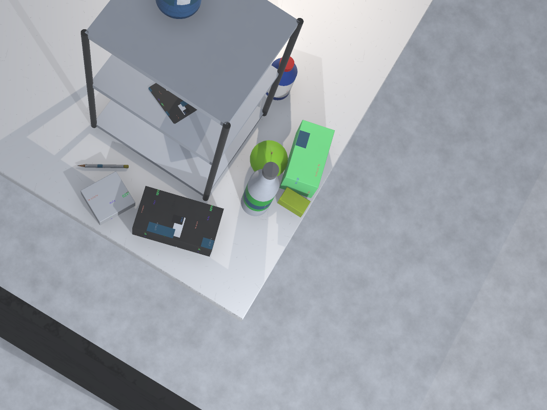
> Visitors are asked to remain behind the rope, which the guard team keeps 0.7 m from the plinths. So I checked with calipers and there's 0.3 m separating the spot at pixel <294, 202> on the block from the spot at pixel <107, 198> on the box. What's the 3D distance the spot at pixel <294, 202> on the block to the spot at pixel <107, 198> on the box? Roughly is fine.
It's 0.3 m.
